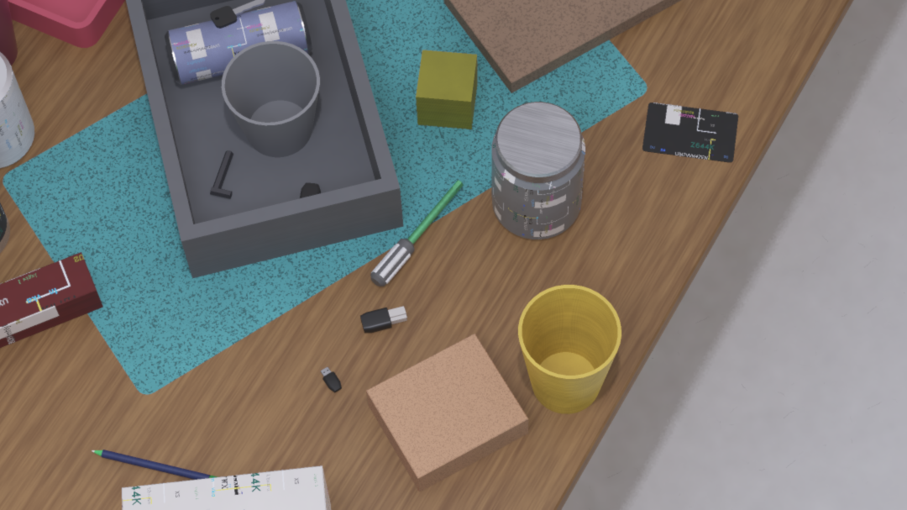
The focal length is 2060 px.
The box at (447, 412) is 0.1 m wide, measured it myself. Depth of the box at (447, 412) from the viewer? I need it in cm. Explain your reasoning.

Real size = 10.0 cm (from the question)
Opposite edges: (390, 442), (504, 381)
Size in pixels = sqrt((504 - 390)^2 + (442 - 381)^2) = 129 px
Distance from the camera = focal length * real size / size in pixels = 2060 * 10.0 / 129 = 159.7 cm
